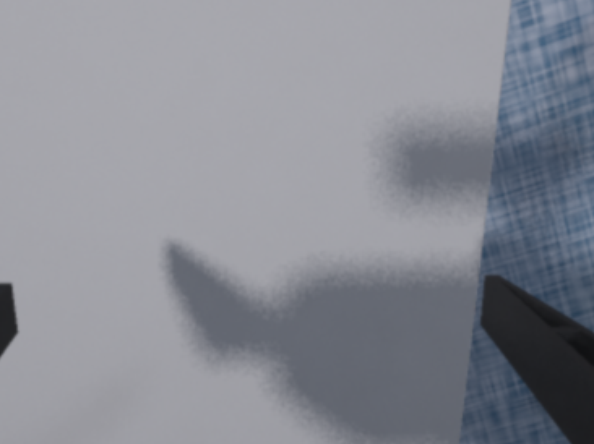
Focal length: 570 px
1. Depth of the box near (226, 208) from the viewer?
Approximately 208 mm
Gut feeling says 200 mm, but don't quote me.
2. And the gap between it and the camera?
Approximately 208 mm
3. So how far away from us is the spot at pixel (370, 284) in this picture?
Approximately 222 mm
